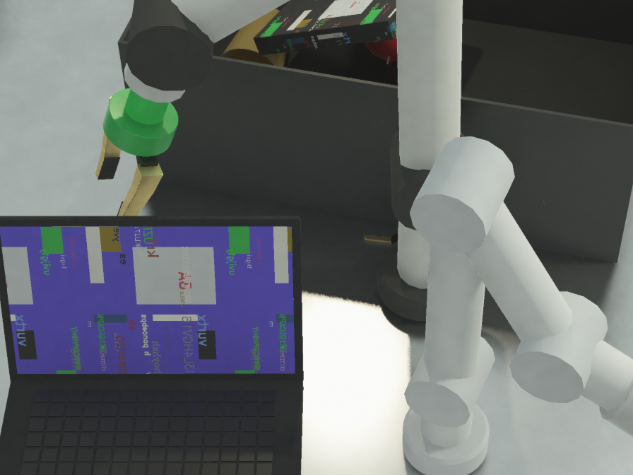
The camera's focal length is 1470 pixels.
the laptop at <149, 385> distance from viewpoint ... 1.62 m
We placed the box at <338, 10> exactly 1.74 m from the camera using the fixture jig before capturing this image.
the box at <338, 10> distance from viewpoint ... 1.74 m
